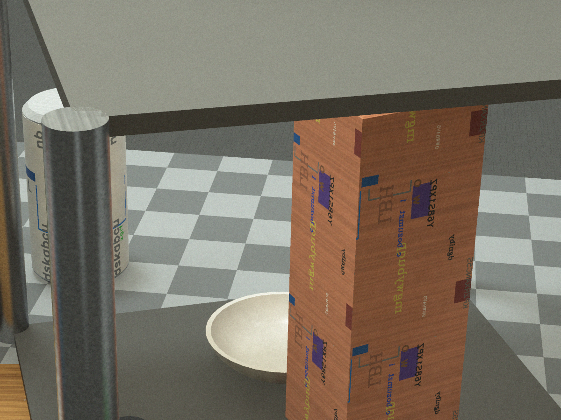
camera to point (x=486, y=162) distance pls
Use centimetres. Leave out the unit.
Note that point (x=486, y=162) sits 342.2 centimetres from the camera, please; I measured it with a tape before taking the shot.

342.2

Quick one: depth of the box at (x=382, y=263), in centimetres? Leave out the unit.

77.5

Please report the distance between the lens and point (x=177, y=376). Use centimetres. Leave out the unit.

93.3

